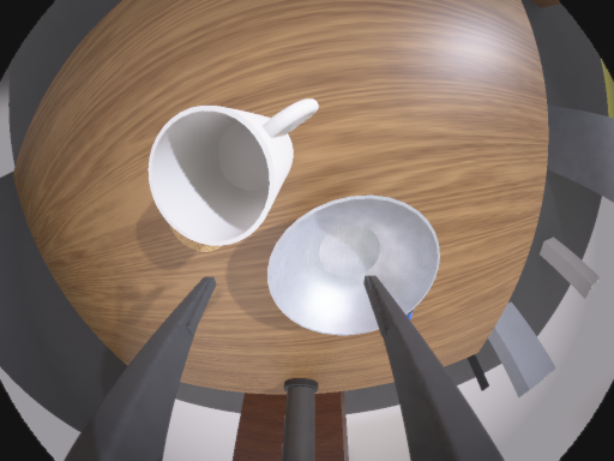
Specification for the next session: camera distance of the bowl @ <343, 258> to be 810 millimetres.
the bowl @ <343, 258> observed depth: 261 millimetres
